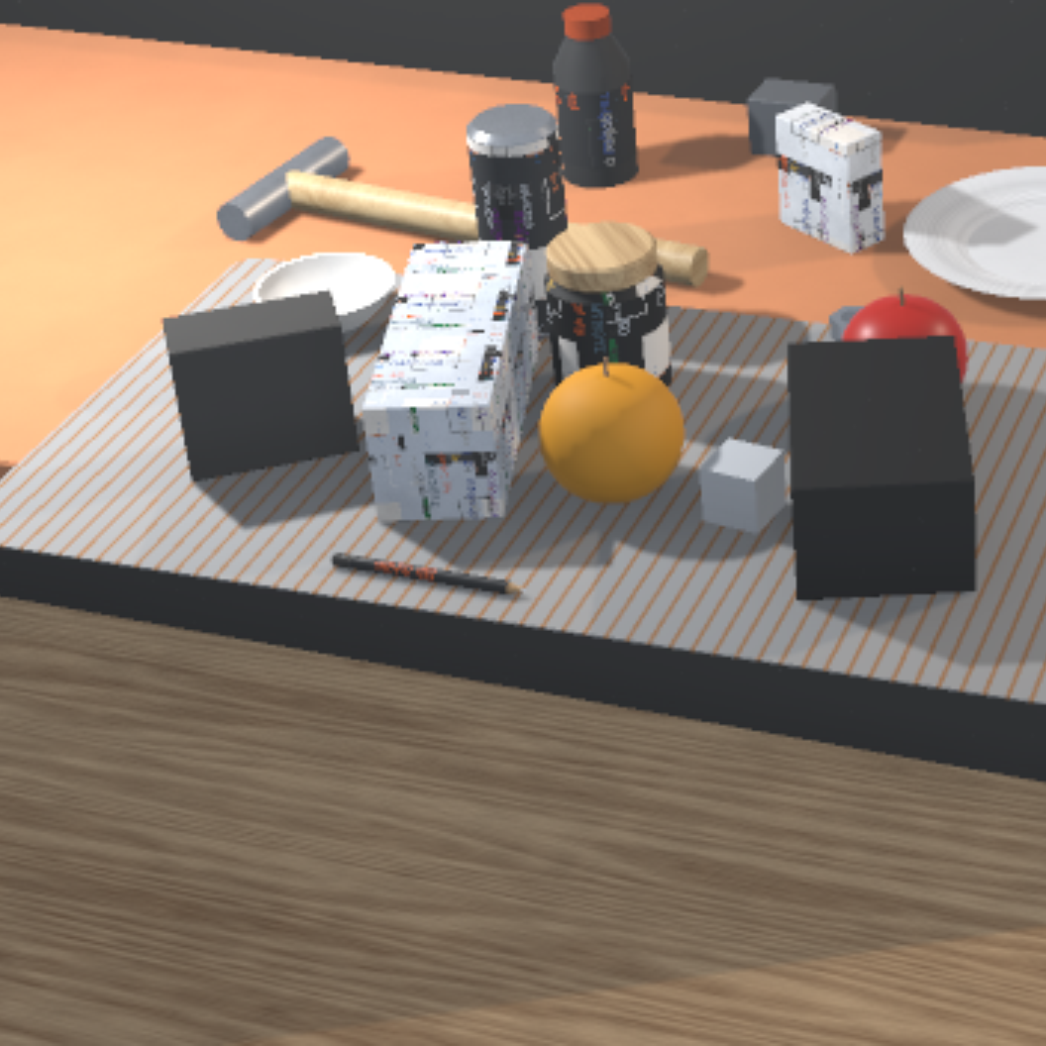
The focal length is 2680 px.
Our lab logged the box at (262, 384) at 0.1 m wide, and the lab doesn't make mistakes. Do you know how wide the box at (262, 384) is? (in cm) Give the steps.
True size ≈ 10.0 cm (as stated)
There's nothing to calculate: the width is 10.0 cm.
